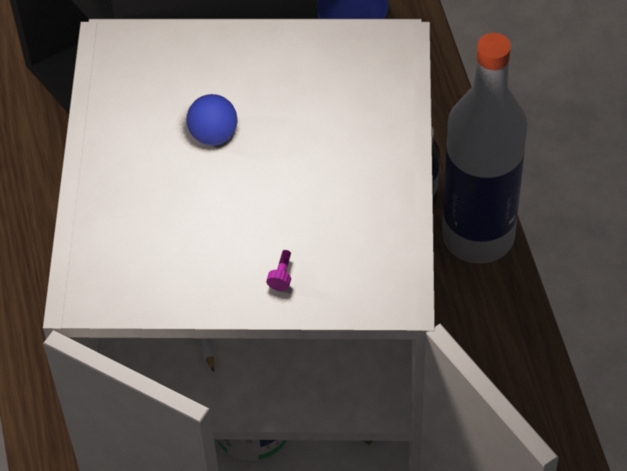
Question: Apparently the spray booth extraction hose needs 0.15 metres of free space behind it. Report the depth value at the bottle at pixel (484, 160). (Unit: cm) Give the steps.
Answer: Real span ≈ 7.4 cm
Opposite edges: (446, 146), (524, 150)
Span in the image = sqrt((524 - 446)^2 + (150 - 146)^2) = 78 px
Focal length ≈ 1840 px
Distance from the camera = focal length * real span / span in the image = 1840 * 7.4 / 78 = 174.6 cm
